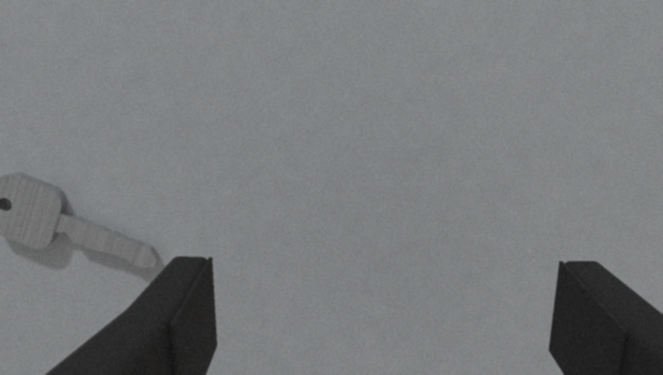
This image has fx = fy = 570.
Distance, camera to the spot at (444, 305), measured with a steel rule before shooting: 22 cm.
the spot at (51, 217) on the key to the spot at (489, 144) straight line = 16 cm.
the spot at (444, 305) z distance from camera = 22 cm.
